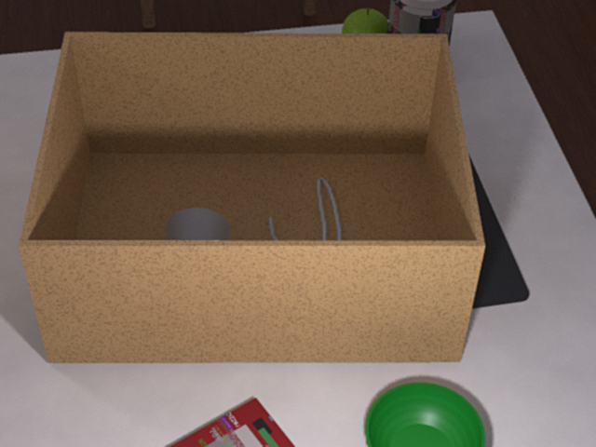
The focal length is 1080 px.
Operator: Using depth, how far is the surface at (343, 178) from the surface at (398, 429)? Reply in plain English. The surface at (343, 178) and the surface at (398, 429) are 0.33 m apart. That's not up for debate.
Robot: The surface at (343, 178) and the surface at (398, 429) are 0.33 m apart.
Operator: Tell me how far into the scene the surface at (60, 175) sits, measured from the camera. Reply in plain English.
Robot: The range from the camera to the surface at (60, 175) is 1.061 m.
